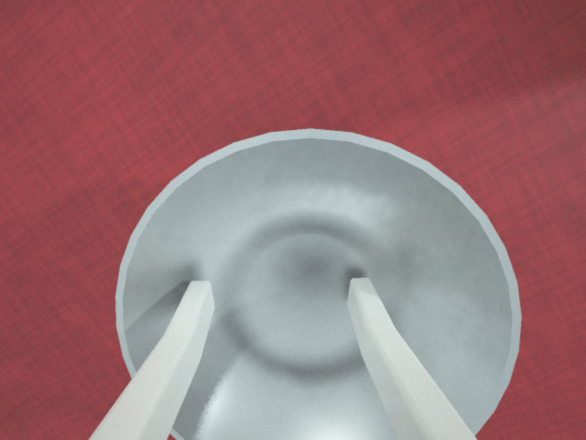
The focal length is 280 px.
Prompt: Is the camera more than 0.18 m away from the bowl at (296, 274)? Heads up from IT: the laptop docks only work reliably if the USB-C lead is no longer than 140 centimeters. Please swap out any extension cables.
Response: no

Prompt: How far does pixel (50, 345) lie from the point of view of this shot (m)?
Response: 0.168

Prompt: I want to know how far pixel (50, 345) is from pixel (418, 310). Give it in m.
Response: 0.21

